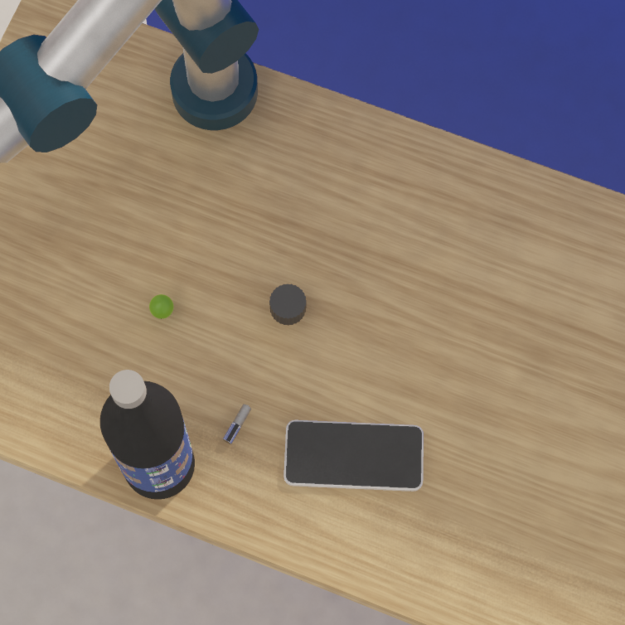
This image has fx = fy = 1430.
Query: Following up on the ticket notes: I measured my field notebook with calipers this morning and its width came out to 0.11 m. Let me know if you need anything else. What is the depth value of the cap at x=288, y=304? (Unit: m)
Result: 1.53 m
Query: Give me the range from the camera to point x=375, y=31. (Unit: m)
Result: 1.98 m
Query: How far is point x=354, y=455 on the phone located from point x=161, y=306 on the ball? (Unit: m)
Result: 0.26 m
